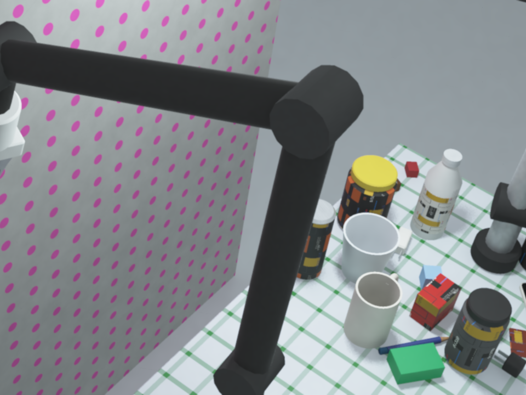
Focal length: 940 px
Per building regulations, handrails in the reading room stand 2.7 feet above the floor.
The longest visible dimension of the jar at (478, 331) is 0.4 feet.
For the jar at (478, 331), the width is 0.2 feet.
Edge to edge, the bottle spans 0.2 feet.
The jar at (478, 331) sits 4.3 feet from the camera.
